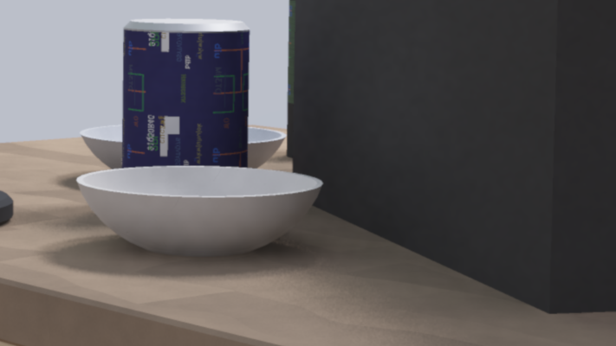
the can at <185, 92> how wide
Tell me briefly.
Something like 2.8 inches.
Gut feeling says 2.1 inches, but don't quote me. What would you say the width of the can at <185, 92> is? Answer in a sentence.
It measures about 2.8 inches.
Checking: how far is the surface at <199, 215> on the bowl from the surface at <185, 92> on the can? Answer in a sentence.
It's about 6.9 inches.
